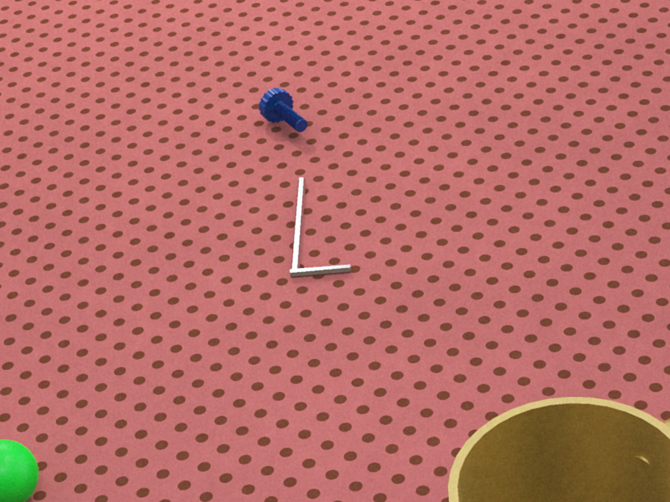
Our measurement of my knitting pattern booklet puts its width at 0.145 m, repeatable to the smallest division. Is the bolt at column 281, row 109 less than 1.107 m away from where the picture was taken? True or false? True
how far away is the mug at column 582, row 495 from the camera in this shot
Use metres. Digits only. 0.561
